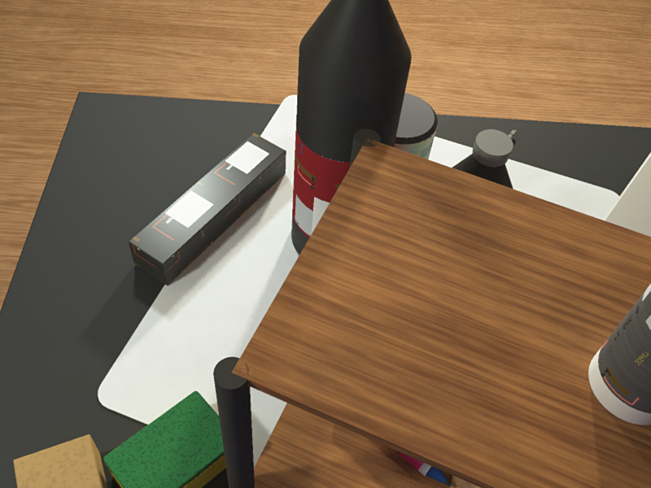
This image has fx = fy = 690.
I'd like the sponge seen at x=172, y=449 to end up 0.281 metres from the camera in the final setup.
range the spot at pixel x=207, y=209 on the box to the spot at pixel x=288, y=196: 0.103 metres
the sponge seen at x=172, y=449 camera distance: 0.537 metres
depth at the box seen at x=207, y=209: 0.685 metres
